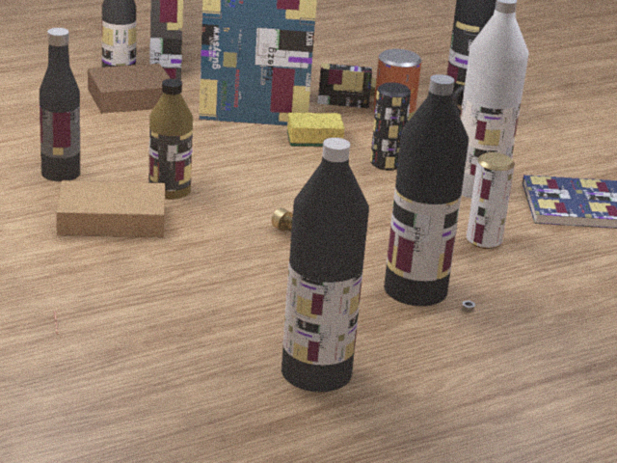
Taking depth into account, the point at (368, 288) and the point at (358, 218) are 1.1 feet apart.
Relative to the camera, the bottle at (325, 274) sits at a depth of 5.1 feet.
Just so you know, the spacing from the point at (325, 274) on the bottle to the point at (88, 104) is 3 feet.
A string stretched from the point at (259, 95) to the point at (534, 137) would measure 1.6 feet.
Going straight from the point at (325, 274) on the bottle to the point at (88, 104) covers 3 feet.
